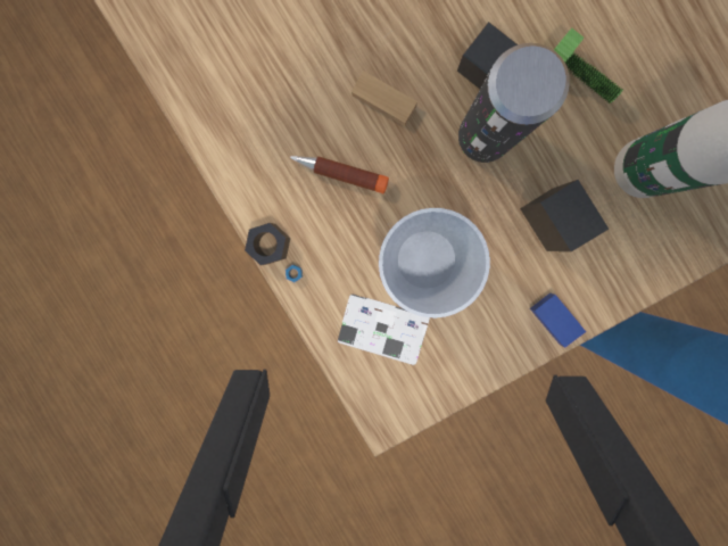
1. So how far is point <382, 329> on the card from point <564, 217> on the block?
~0.201 m
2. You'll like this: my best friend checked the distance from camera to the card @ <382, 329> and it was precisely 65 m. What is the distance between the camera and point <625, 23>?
0.378 m from the camera.
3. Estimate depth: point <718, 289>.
Somewhere near 1.005 m.
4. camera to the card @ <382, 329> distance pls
About 0.416 m, going by the photo. Is 65 m a typo?
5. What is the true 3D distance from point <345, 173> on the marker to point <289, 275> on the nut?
approx 0.119 m
